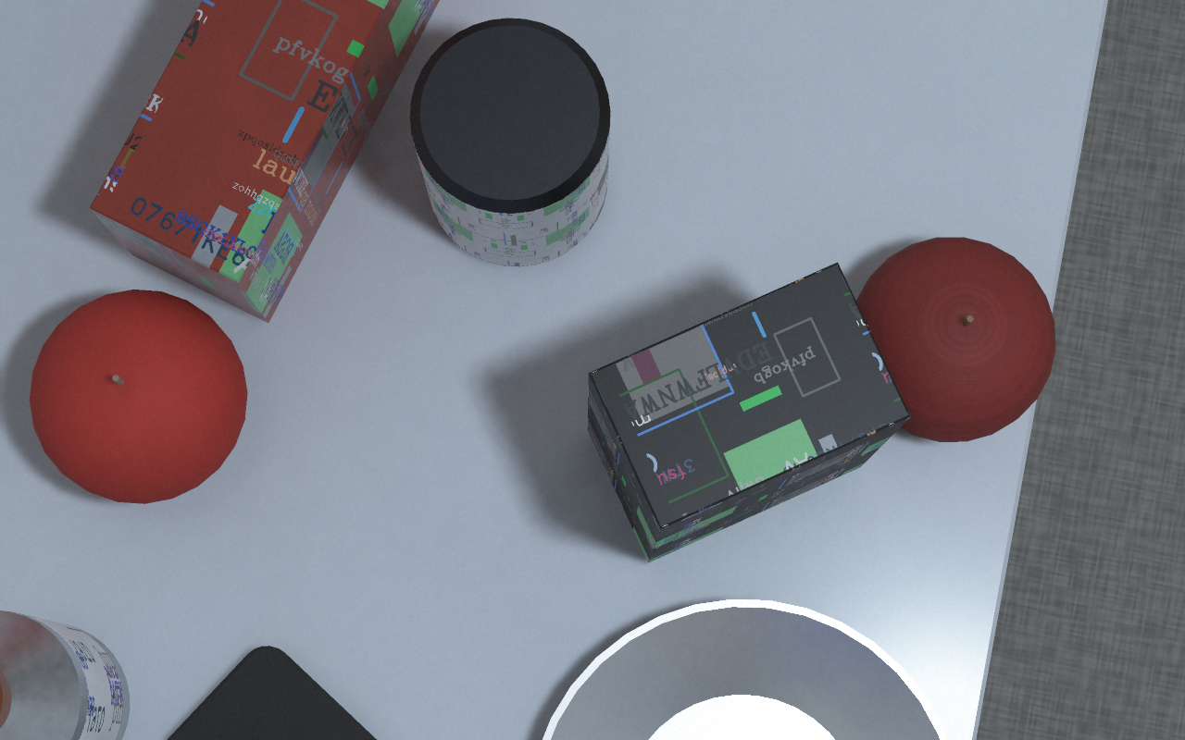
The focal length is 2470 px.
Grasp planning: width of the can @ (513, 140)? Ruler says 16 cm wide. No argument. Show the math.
Real size ~ 16.0 cm (from the question)
There's nothing to calculate: the width is 16.0 cm.
